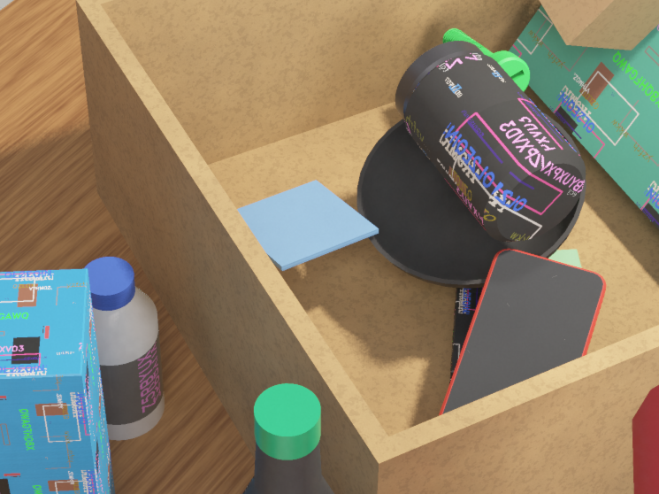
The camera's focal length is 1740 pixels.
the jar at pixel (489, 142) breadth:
70 millimeters
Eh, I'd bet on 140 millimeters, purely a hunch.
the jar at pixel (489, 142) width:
70 millimeters
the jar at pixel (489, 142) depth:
1036 millimeters
